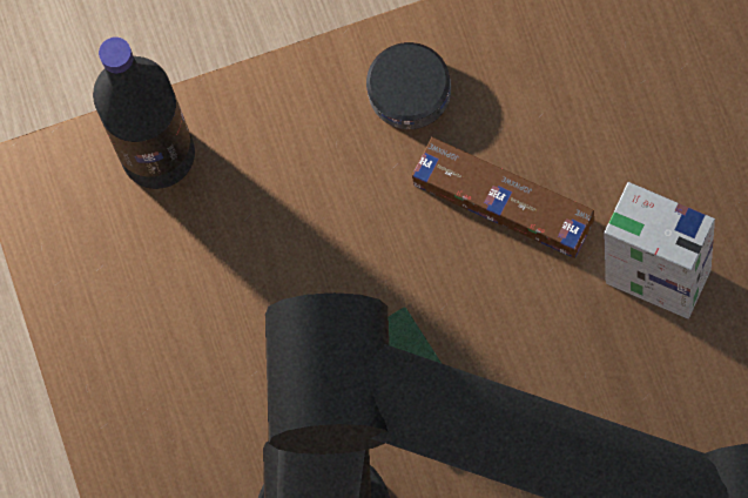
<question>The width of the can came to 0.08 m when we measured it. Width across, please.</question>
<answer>0.08 m</answer>
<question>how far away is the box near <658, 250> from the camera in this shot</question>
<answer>Around 3.01 m</answer>
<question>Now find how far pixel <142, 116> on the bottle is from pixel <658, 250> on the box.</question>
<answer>Around 0.48 m</answer>
